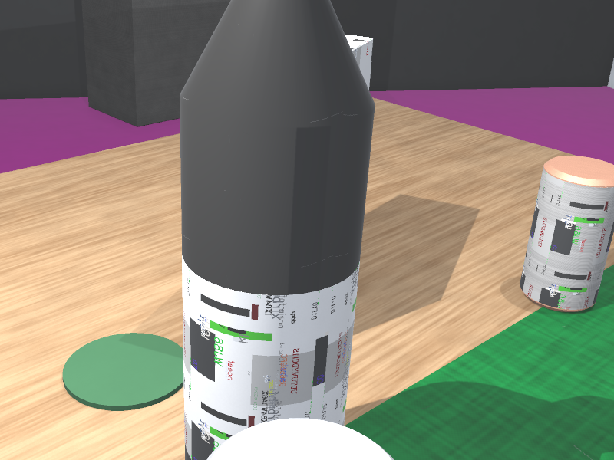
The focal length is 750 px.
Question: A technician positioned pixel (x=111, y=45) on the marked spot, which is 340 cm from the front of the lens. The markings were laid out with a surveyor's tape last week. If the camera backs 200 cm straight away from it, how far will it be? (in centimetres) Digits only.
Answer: 540

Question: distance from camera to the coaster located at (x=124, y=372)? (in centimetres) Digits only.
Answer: 58.9

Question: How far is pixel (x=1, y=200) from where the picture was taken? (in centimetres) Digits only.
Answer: 88.8

